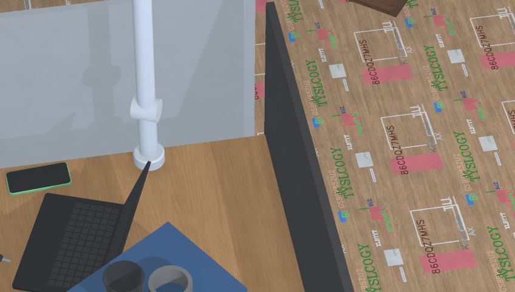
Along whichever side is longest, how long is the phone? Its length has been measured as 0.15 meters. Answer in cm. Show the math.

Physical size ≈ 15.0 cm (given)
No estimate is needed, so the answer is 15.0 cm.
